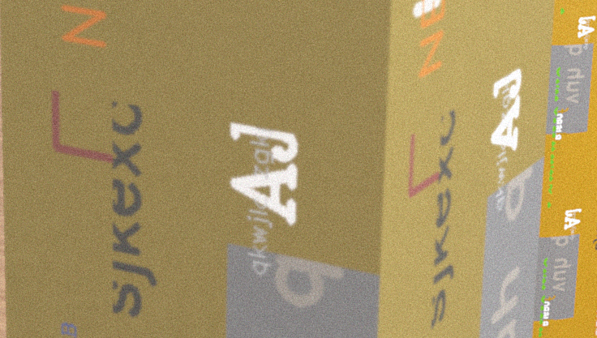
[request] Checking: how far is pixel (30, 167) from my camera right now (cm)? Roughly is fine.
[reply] 37 cm
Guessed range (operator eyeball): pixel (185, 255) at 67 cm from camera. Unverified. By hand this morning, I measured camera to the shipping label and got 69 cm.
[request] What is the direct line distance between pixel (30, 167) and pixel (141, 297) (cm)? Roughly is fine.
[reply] 3 cm
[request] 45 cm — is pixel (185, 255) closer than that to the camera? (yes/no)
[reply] Yes
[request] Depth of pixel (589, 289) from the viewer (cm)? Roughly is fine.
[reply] 60 cm
